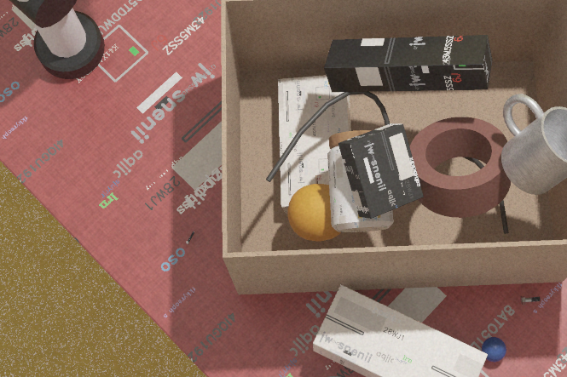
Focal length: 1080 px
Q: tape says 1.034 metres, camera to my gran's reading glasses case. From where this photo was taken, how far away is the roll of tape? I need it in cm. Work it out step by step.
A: True size ≈ 9.4 cm
Opposite edges: (417, 172), (500, 162)
Size in pixels = sqrt((500 - 417)^2 + (172 - 162)^2) = 84 px
Depth = focal length * true size / size in pixels = 1080 * 9.4 / 84 = 120.9 cm
